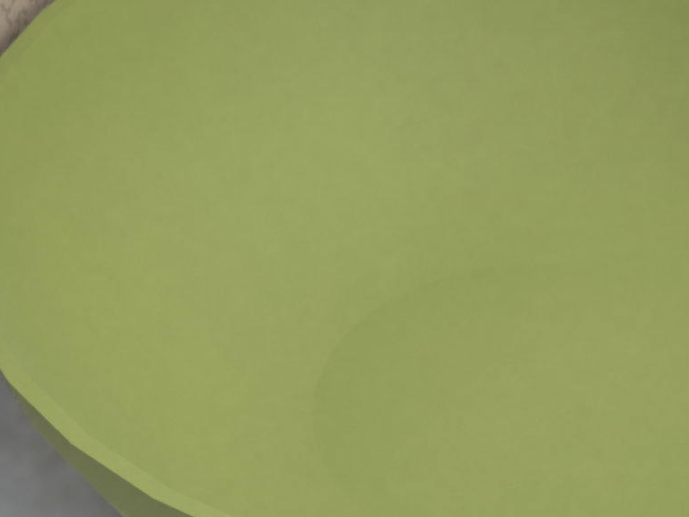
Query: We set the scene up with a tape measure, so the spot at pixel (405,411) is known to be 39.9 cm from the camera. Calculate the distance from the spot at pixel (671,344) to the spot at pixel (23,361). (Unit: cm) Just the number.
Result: 8.5
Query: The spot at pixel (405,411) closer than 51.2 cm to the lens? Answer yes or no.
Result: yes
